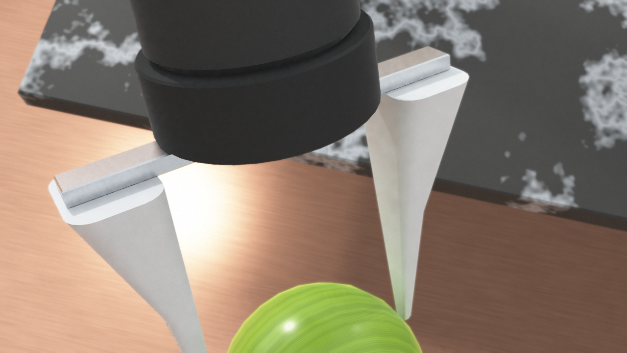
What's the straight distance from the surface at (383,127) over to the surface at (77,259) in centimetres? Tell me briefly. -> The straight-line distance between the surface at (383,127) and the surface at (77,259) is 107.8 cm.
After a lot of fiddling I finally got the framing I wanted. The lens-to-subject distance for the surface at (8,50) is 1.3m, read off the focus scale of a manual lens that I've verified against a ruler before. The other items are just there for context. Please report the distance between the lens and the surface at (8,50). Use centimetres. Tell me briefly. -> The range from the camera to the surface at (8,50) is 130 cm.
